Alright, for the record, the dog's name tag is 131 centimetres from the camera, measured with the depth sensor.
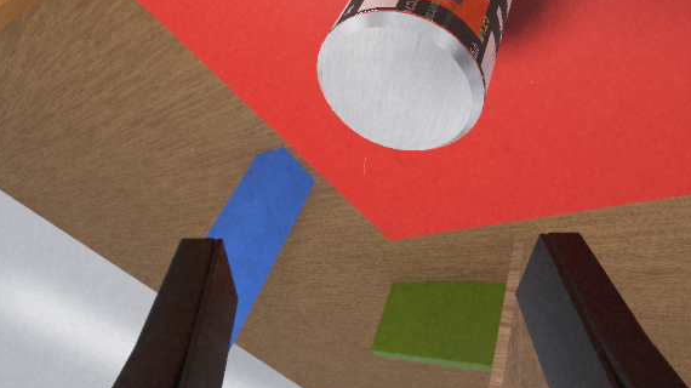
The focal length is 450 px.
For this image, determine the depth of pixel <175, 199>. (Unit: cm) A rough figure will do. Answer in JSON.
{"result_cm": 260}

